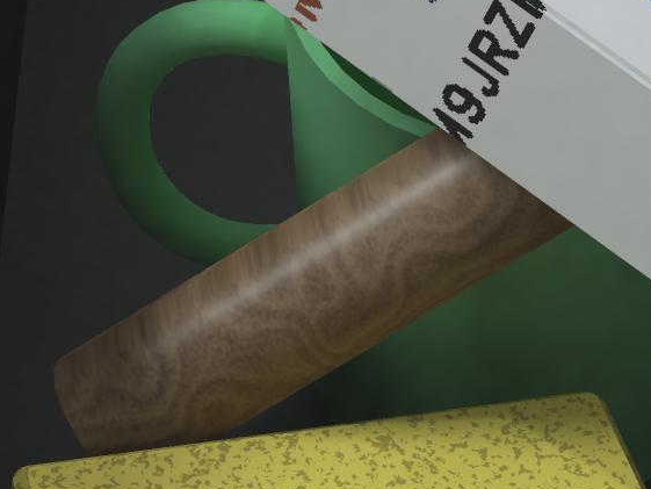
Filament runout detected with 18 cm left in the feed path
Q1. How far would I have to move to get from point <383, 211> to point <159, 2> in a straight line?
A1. That's roughly 20 cm.

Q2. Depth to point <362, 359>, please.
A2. Roughly 64 cm from the viewpoint.

